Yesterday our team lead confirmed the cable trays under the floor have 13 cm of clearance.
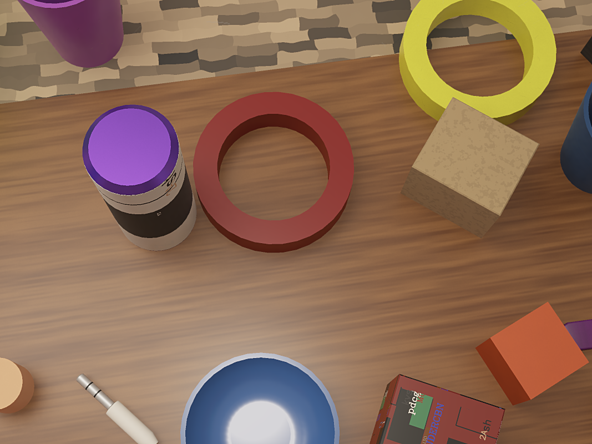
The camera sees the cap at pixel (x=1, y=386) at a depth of 57 cm.
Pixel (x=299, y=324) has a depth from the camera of 62 cm.
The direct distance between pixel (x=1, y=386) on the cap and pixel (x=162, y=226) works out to 14 cm.
